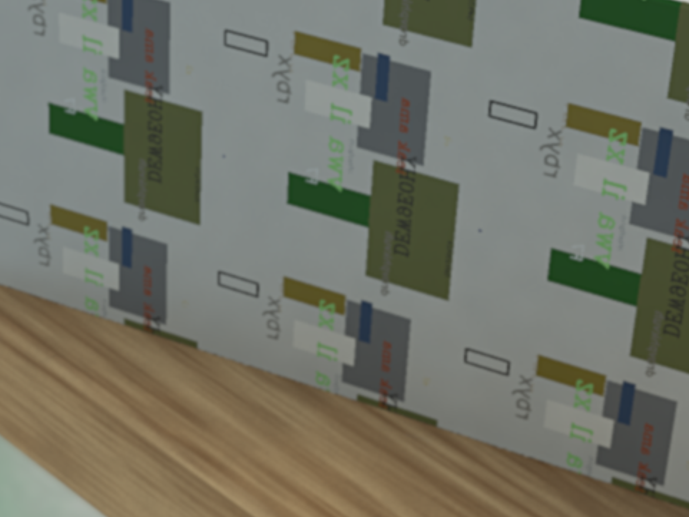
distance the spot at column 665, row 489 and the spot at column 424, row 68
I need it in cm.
about 8.7 centimeters
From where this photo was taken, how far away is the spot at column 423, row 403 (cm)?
about 41.7 centimeters
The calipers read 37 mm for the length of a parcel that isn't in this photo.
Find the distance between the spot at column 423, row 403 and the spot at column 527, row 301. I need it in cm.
about 3.3 centimeters
